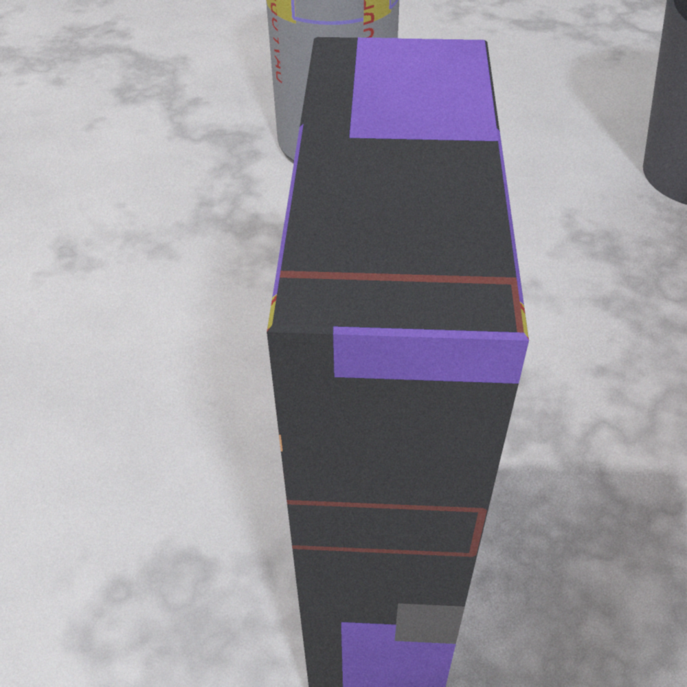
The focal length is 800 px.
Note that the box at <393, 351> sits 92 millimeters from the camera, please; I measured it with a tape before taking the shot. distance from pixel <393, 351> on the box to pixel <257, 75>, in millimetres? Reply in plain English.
Measured in 3D, the distance from pixel <393, 351> on the box to pixel <257, 75> is 326 millimeters.
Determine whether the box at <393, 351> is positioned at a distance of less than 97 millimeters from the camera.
Yep
